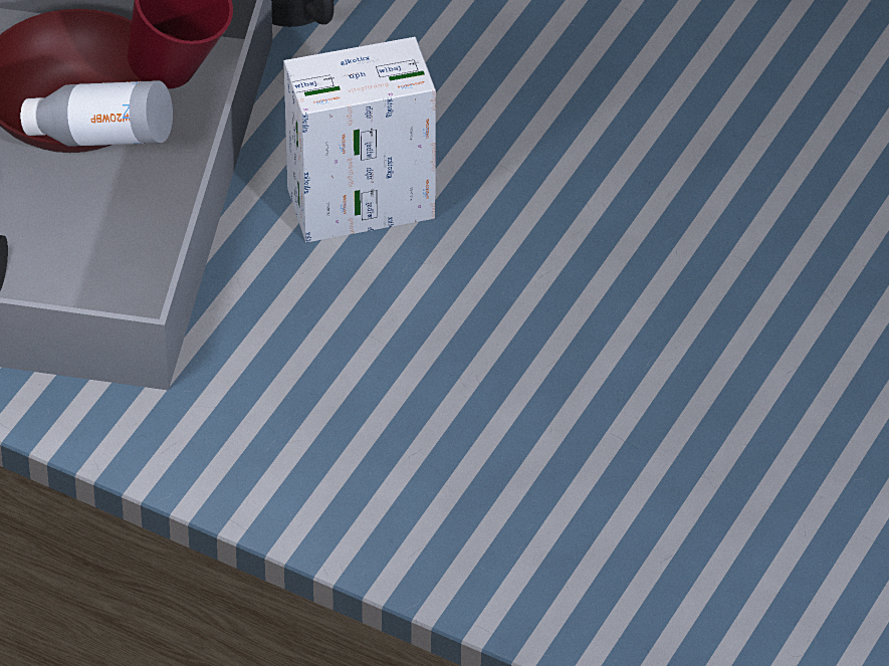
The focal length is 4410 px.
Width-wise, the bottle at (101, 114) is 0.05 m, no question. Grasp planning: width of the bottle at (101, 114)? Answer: 0.05 m.
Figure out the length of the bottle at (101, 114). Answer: Around 0.12 m.
